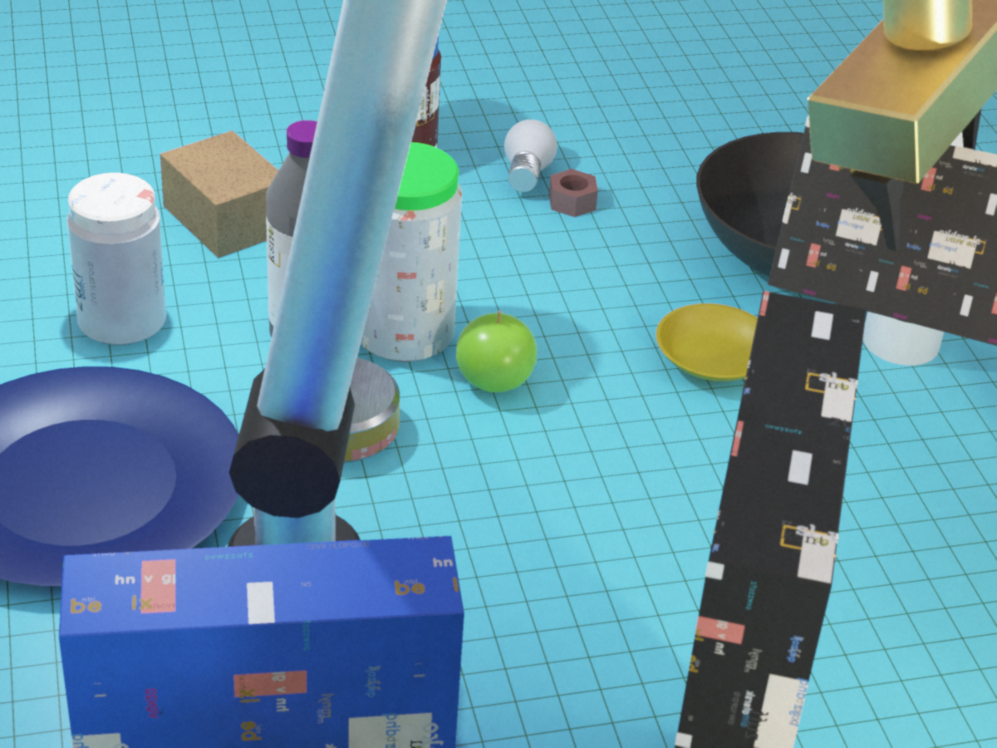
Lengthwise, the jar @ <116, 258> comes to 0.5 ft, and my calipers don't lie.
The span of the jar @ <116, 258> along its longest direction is 0.5 ft.
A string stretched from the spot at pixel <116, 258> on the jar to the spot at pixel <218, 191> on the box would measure 0.6 ft.
